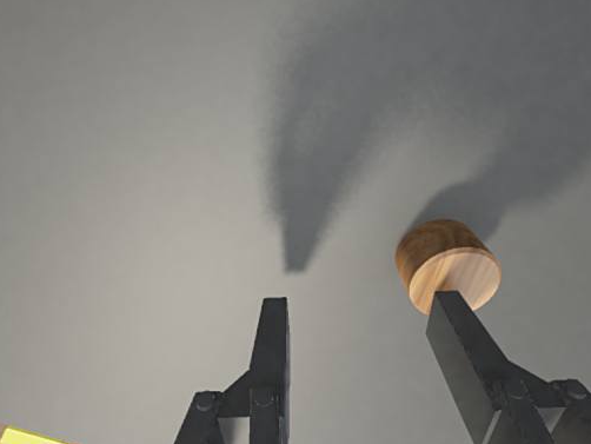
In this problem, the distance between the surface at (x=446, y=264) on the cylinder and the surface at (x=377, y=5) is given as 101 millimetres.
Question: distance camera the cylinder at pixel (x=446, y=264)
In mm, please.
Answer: Approx. 141 millimetres.

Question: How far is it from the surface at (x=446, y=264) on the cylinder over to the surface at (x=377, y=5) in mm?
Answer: 101 millimetres.

